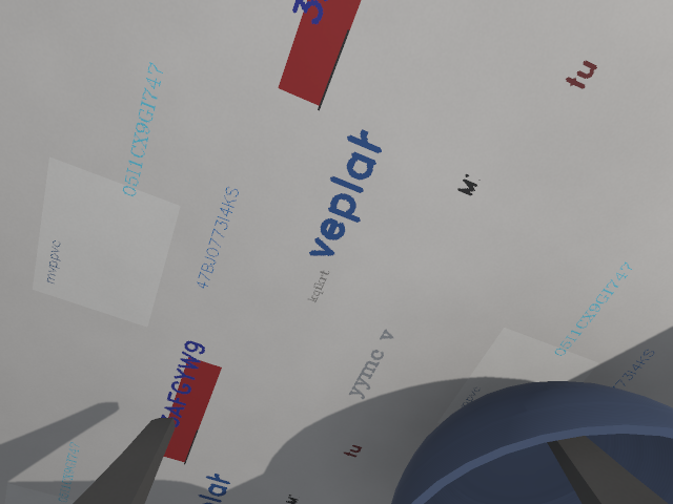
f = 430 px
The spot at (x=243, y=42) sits 11.5cm from the camera.
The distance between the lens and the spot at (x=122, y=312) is 15.1cm.
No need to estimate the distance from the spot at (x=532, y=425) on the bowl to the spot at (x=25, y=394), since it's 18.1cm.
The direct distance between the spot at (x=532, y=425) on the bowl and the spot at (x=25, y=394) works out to 18.1cm.
